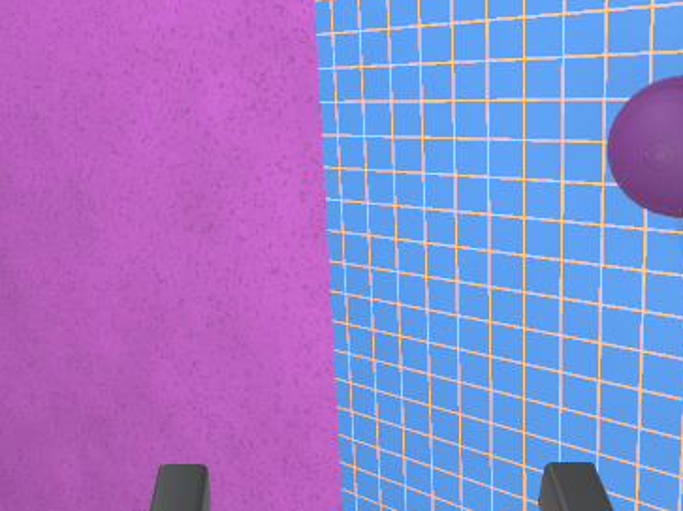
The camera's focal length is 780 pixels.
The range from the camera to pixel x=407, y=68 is 11.7 in.
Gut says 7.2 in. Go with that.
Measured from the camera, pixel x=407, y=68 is 11.7 in away.
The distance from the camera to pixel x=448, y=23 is 11.1 in.
